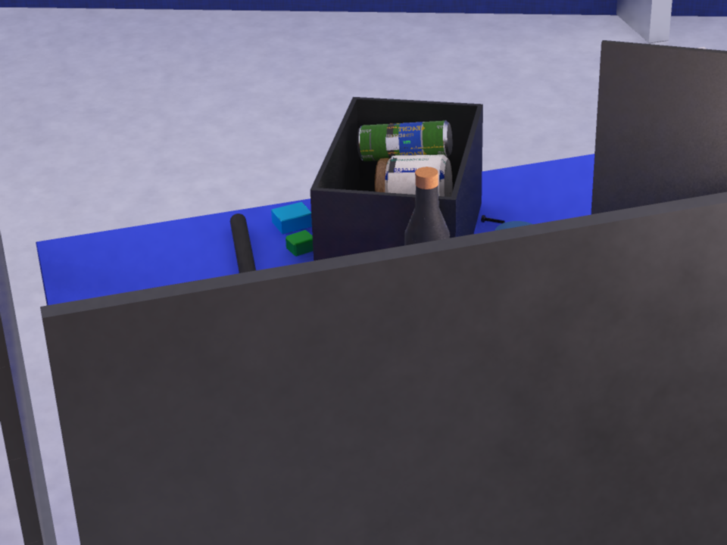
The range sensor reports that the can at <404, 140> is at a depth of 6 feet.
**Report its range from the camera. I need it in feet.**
The camera is 6 feet from the can at <404, 140>.

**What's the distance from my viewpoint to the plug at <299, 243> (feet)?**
Depth: 6.1 feet.

